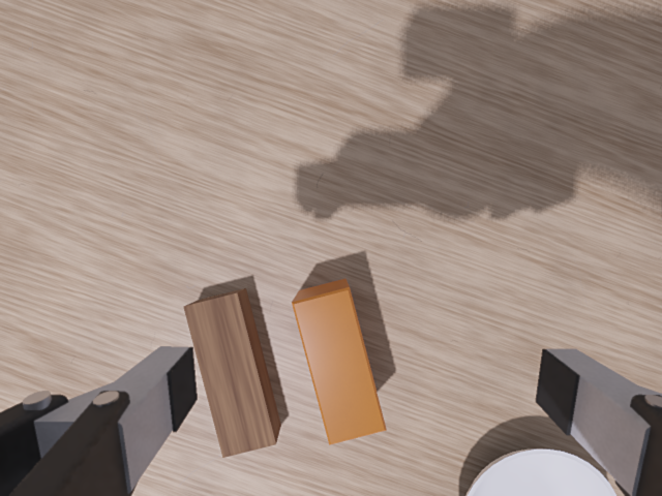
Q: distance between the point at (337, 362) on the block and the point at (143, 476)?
About 19 cm
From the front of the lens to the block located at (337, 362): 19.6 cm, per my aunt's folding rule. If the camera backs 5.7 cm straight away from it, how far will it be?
25.3 cm
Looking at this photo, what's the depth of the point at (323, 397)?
About 19.6 cm
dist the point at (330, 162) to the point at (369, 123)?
About 4.2 cm
